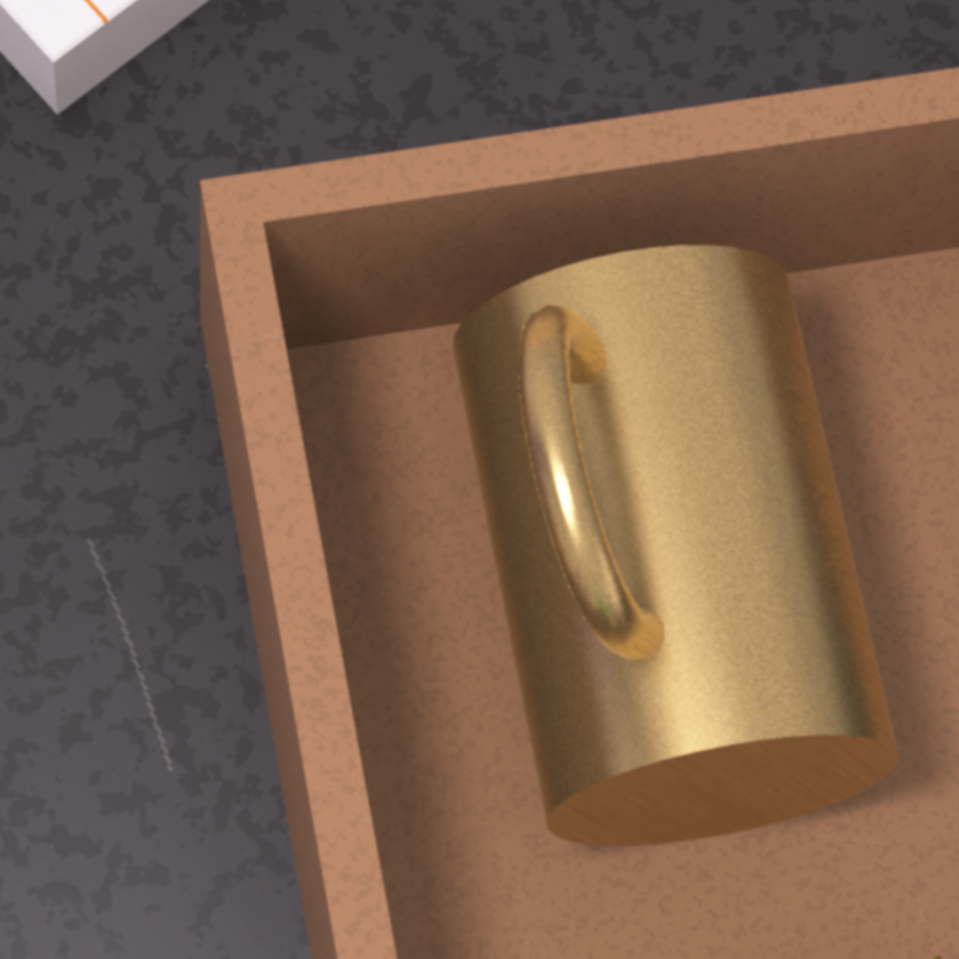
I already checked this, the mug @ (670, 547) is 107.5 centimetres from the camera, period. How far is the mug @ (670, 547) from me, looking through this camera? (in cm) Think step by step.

Depth = 107.5 cm, as given
So the depth is 107.5 cm.
